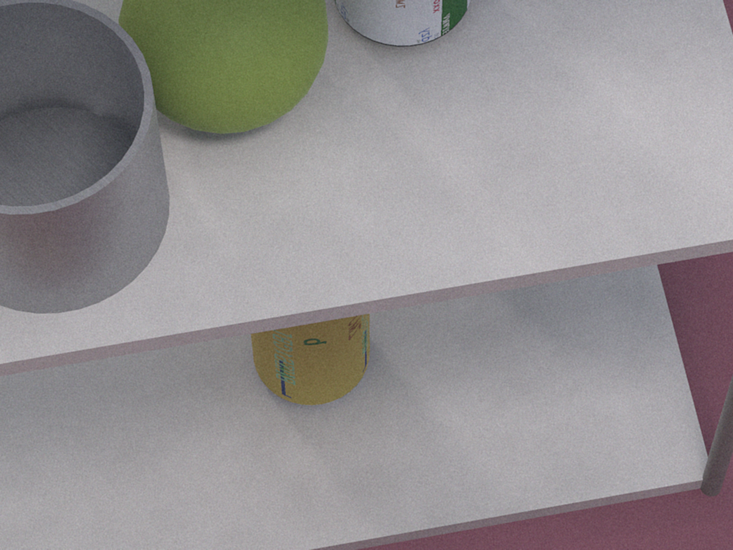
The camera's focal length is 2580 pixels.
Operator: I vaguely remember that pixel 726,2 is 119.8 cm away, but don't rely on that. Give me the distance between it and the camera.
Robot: 127 cm.
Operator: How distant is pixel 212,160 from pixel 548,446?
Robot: My estimate is 27.6 cm.
